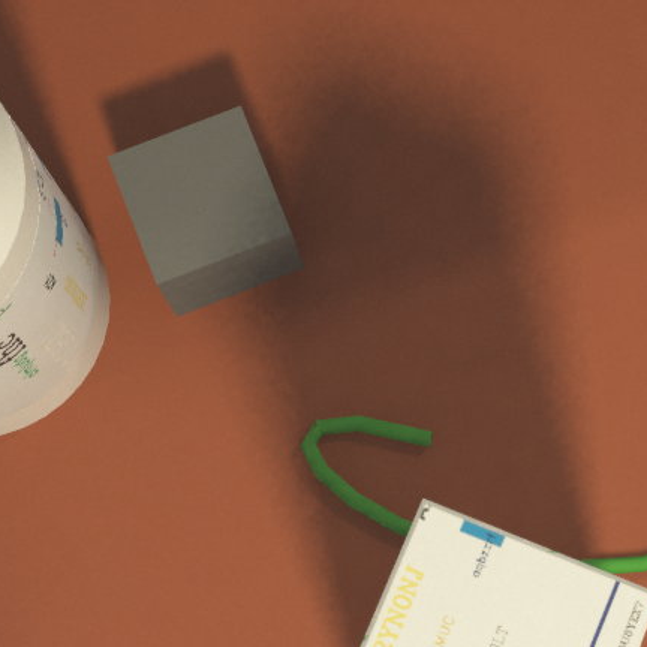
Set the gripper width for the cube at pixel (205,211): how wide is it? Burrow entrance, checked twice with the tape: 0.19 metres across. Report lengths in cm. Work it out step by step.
Depth ≈ 54.8 cm
Endpoints: (140, 237), (271, 186)
Span in pixels = √((271 - 140)² + (237 - 186)²) = 141 px
Focal length ≈ 2520 px
Real span = depth × span in pixels / focal length = 54.8 × 141 / 2520 = 3.1 cm
